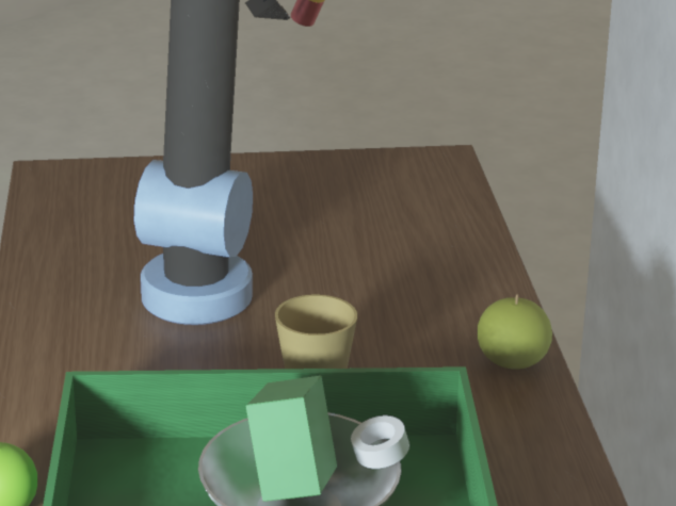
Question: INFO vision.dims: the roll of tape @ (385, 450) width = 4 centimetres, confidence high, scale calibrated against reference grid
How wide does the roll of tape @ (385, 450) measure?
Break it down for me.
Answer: True size = 4.0 cm (as stated)
So the width is 4.0 cm.
